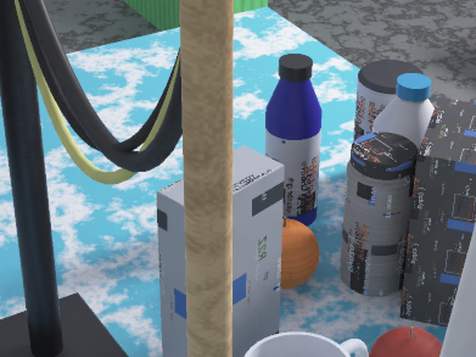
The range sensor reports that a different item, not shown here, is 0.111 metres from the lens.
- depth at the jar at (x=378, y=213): 0.93 metres
